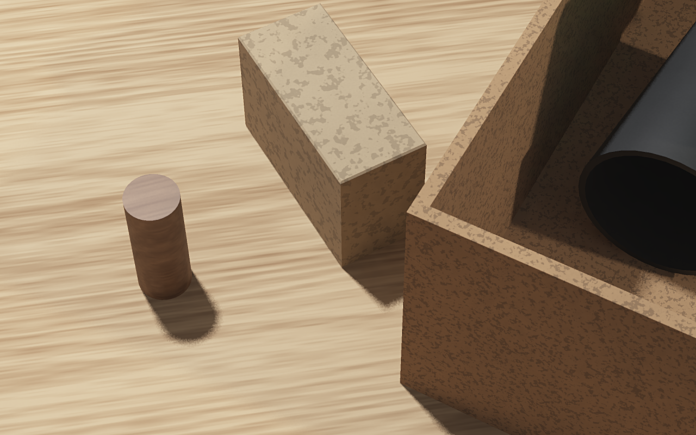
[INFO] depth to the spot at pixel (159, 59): 79.2 centimetres.
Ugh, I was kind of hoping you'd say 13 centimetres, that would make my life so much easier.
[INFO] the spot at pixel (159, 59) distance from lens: 79.2 centimetres.
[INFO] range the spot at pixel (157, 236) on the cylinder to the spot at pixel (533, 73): 16.3 centimetres.
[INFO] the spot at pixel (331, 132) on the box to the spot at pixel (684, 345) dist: 18.8 centimetres.
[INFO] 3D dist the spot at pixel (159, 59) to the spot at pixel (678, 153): 26 centimetres.
